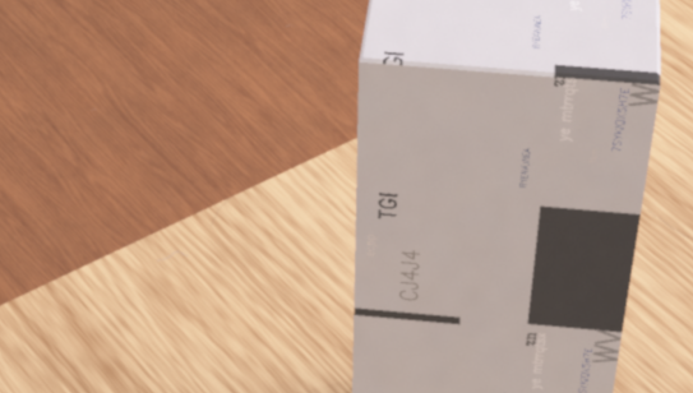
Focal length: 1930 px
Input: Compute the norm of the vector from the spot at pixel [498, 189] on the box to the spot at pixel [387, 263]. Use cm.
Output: around 4 centimetres
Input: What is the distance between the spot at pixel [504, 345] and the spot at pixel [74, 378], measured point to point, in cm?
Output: around 17.7 centimetres
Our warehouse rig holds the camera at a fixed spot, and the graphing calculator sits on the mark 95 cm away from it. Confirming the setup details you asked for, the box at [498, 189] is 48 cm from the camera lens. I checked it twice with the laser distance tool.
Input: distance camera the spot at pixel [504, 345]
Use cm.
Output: around 51.7 centimetres
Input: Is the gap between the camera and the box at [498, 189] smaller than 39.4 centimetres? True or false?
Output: false
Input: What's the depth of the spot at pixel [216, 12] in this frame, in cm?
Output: around 186.1 centimetres
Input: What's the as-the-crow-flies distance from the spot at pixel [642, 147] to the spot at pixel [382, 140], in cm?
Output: around 6.3 centimetres
